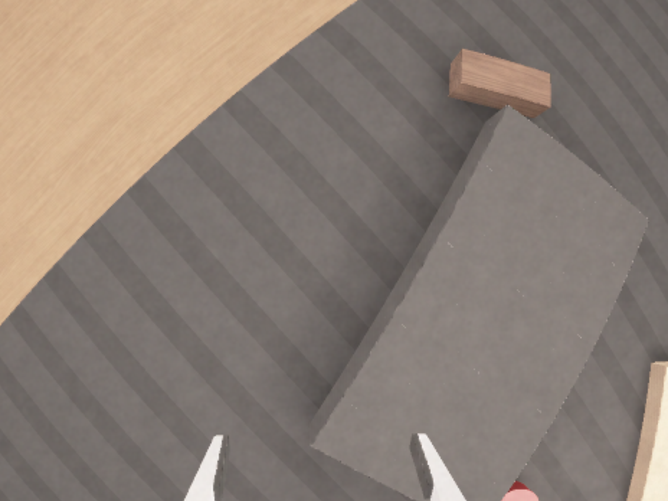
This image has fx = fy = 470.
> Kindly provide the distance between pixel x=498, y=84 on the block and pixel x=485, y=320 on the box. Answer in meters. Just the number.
0.161
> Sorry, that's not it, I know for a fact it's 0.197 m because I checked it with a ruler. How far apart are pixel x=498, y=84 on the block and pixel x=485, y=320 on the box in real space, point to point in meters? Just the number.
0.197
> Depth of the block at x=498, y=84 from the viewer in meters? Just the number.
0.373
